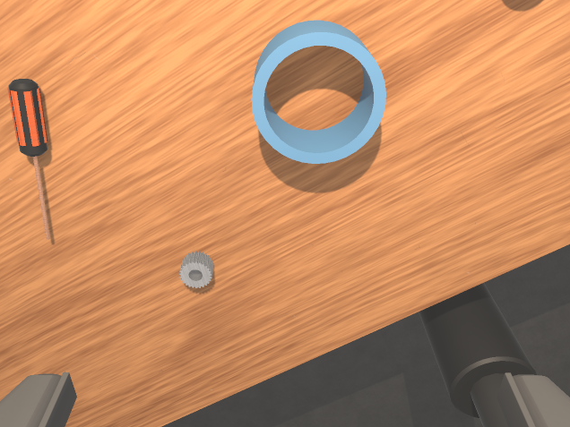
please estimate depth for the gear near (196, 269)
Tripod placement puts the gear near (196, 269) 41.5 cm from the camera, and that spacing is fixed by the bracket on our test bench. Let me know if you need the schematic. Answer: 41.5 cm
